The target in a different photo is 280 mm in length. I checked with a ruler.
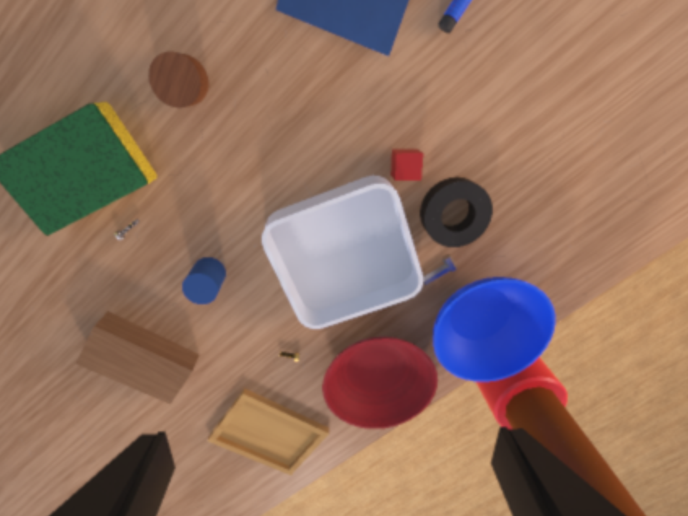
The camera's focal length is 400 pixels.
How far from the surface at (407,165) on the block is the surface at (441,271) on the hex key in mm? ~120 mm
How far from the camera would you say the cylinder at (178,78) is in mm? ~309 mm
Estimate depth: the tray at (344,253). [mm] ~401 mm
